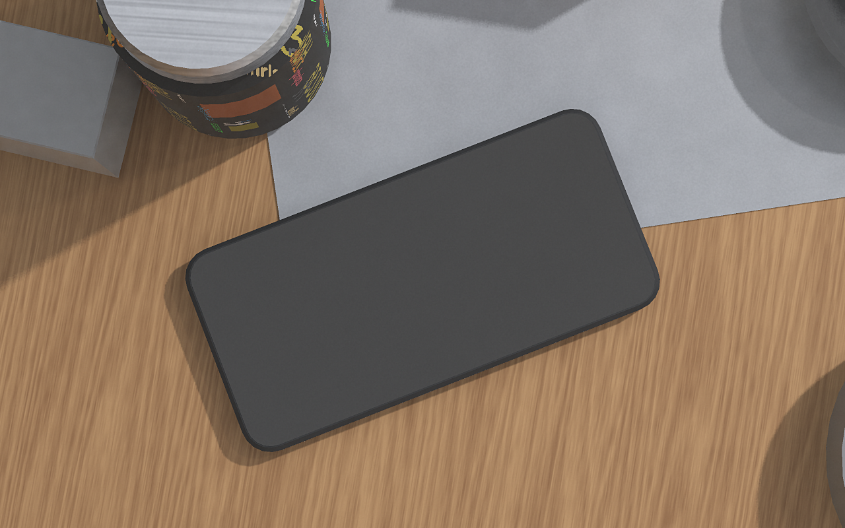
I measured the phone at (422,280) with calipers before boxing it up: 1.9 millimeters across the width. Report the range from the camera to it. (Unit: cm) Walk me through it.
1.9 millimeters can't be right, so I'll go by the picture.
True span ≈ 7.3 cm
Edge pixels: (383, 180), (461, 379)
Span in pixels = sqrt((461 - 383)^2 + (379 - 180)^2) = 214 px
Focal length ≈ 1820 px
Depth = focal length * true span / span in pixels = 1820 * 7.3 / 214 = 62.1 cm
